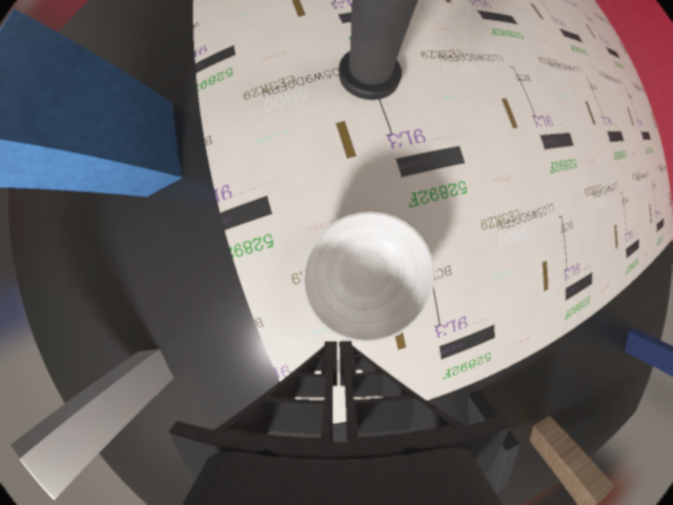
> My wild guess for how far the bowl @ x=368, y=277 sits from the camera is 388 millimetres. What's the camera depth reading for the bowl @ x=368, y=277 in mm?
approximately 333 millimetres
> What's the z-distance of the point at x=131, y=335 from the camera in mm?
approximately 1376 millimetres
